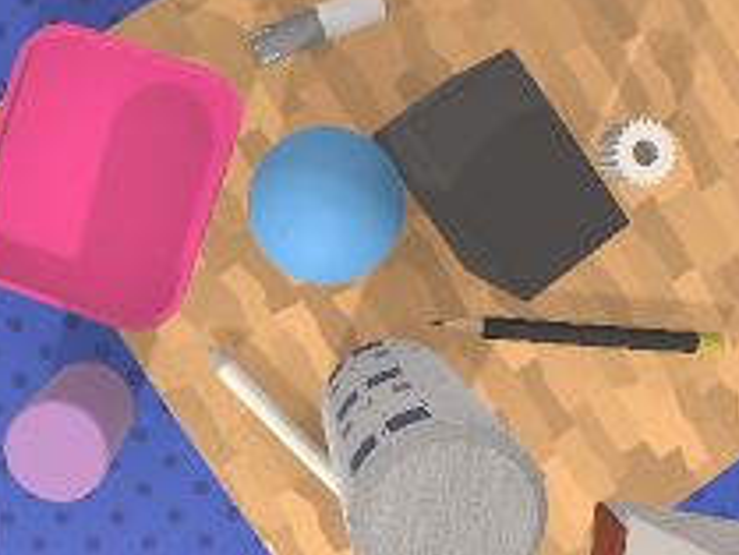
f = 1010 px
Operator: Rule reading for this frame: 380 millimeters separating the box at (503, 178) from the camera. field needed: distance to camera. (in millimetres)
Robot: 380 millimeters
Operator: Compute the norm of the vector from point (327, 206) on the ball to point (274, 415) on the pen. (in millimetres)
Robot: 125 millimeters
